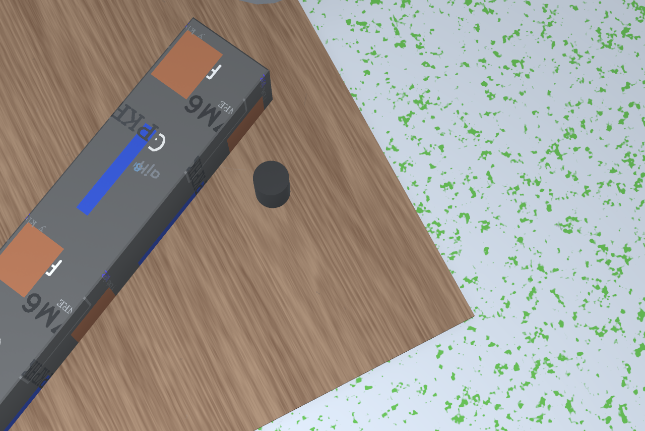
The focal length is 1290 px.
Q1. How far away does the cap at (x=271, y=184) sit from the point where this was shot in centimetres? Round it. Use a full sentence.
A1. The depth of the cap at (x=271, y=184) is 59 cm.

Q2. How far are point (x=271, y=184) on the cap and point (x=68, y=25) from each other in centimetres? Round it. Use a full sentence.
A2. As the crow flies, point (x=271, y=184) on the cap to point (x=68, y=25) is 14 cm.

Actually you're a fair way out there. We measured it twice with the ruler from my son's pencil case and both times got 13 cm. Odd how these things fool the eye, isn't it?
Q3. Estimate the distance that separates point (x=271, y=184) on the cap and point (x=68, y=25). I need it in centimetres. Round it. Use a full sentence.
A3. As the crow flies, point (x=271, y=184) on the cap to point (x=68, y=25) is 13 cm.

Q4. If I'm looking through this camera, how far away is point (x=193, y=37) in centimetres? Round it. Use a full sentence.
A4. Seen from the camera, point (x=193, y=37) lies at a depth of 56 cm.

